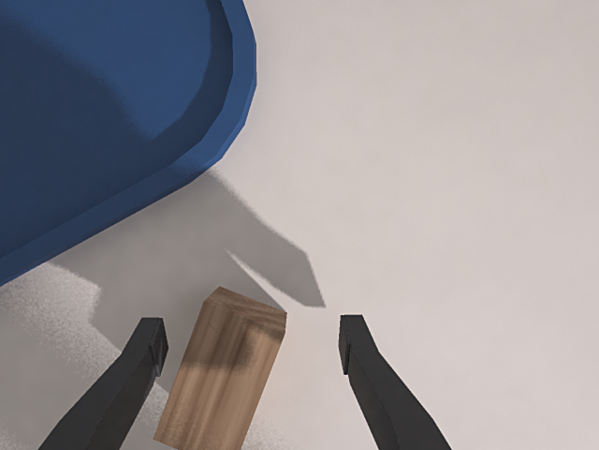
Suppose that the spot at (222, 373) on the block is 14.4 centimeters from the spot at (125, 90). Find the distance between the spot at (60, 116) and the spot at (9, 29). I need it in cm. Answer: 5.2
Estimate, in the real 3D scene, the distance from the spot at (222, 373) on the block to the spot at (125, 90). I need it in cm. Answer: 14.4
